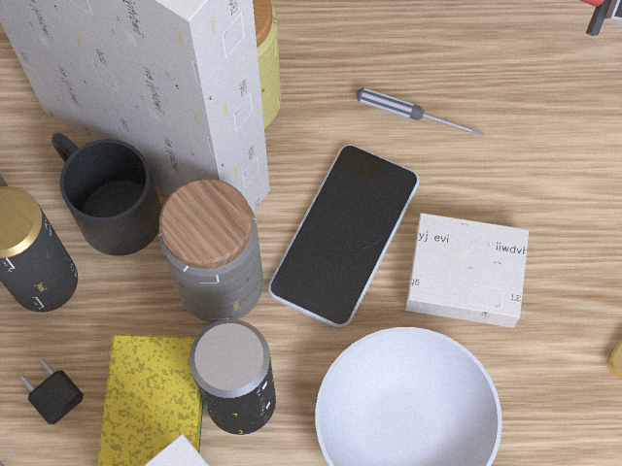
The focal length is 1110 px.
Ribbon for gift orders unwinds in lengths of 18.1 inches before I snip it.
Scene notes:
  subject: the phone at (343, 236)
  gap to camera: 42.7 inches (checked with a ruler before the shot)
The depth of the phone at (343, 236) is 42.7 inches.
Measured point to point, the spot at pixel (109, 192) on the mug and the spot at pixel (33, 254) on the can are 7.1 inches apart.
